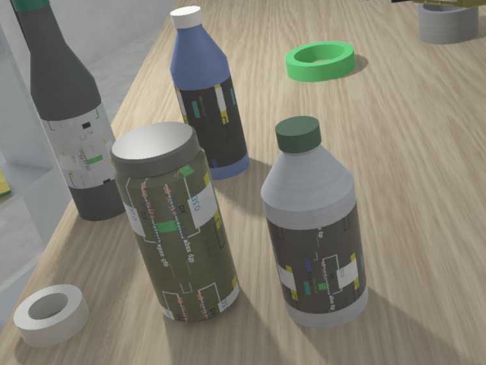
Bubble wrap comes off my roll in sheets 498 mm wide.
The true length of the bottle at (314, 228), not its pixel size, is 160 mm.
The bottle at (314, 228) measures 64 mm across.
